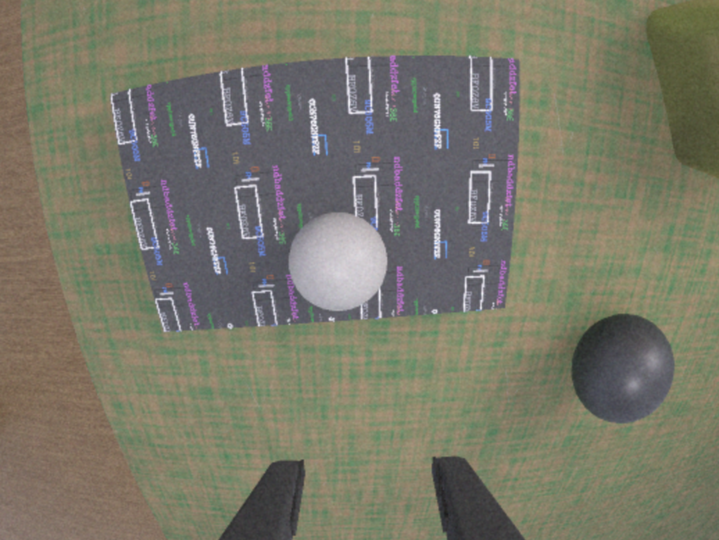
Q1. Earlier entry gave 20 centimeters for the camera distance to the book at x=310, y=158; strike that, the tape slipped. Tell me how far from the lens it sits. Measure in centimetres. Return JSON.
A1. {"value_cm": 17.8}

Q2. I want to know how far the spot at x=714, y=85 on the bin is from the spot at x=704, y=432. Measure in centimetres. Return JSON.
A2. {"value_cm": 35.3}

